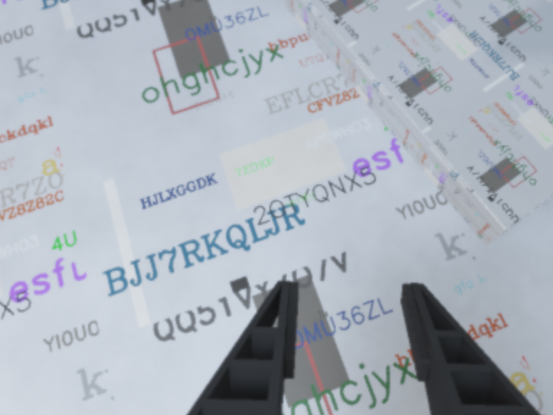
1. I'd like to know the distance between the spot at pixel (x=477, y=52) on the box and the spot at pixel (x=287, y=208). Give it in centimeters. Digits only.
13.6
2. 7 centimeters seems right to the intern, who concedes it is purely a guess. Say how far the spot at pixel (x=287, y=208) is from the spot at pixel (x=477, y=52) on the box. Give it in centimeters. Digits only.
13.6
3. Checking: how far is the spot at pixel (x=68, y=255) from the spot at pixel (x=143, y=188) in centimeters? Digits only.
5.5
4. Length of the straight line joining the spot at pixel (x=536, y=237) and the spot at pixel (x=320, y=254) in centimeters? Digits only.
11.8
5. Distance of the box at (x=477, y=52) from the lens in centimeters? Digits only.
27.7
